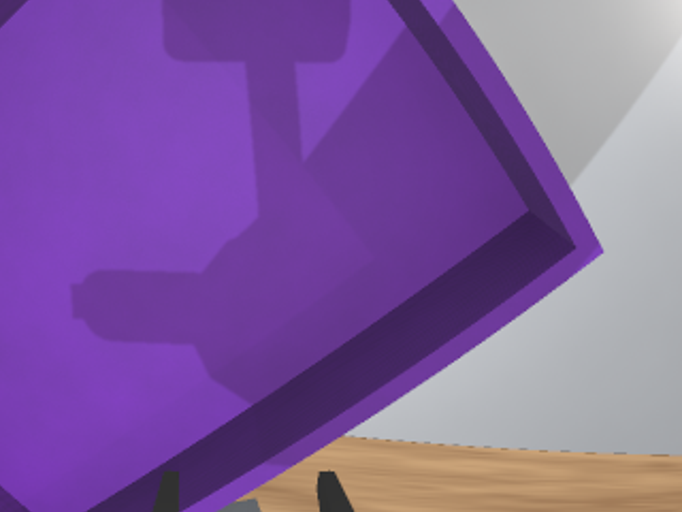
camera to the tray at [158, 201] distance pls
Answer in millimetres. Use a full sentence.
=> Measured from the camera, the tray at [158, 201] is 223 mm away.
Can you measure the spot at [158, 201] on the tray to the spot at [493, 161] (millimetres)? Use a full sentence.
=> Between the spot at [158, 201] on the tray and the spot at [493, 161], the distance is 120 mm.
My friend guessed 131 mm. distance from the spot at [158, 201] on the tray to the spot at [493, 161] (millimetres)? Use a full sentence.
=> In the real scene, the spot at [158, 201] on the tray and the spot at [493, 161] are separated by 120 mm, point to point.
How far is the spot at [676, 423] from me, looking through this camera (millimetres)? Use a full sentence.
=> The camera sees the spot at [676, 423] at a depth of 296 mm.
